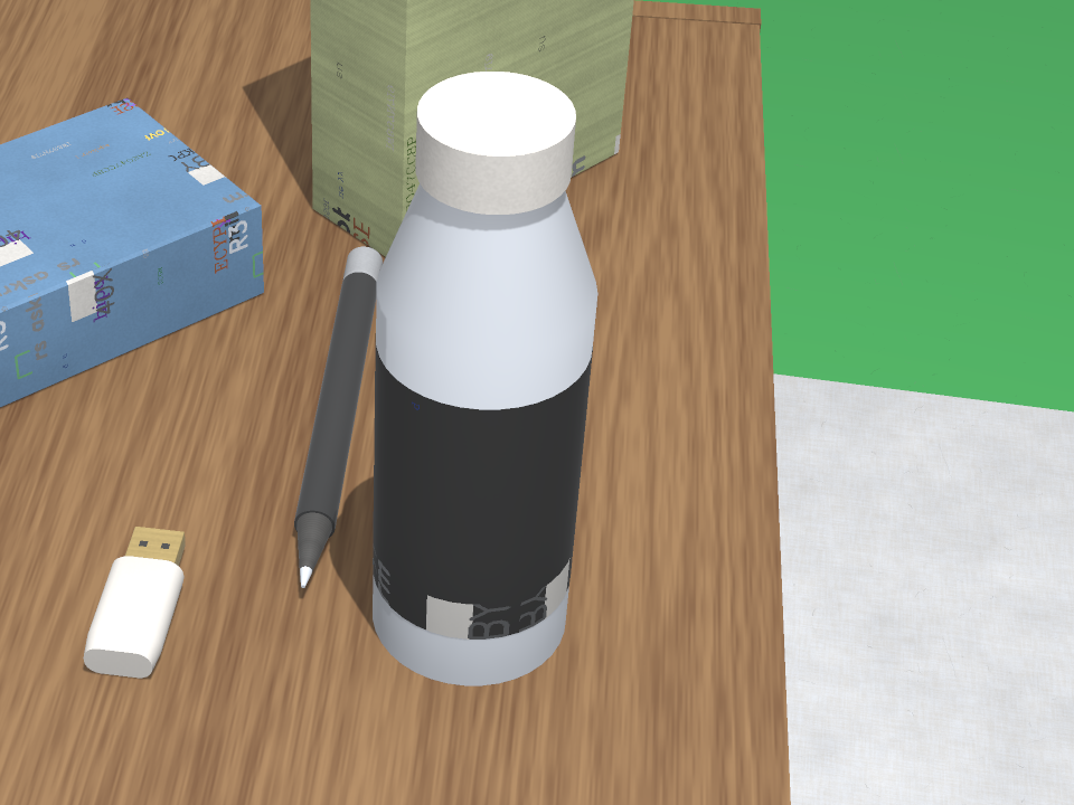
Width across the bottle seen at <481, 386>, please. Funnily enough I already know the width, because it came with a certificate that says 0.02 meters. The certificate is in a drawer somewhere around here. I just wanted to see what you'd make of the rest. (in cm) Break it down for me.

Actual size = 2.0 cm (as stated)
Answer: 2.0 cm
